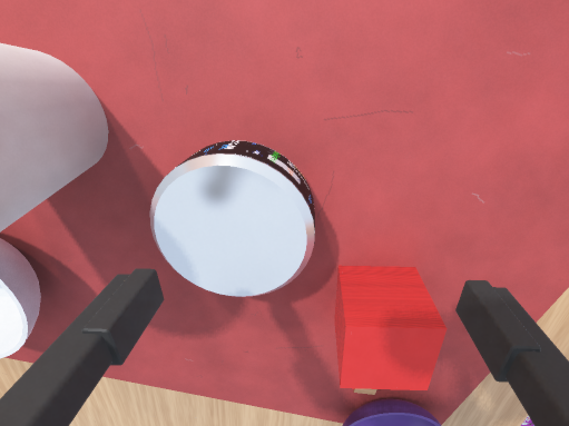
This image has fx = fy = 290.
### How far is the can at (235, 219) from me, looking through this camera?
14.5 centimeters

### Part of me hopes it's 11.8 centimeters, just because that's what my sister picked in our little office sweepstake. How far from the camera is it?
14.5 centimeters

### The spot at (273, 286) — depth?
16.2 centimeters

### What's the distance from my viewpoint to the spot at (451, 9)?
12.6 centimeters

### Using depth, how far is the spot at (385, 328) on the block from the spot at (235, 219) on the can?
9.5 centimeters

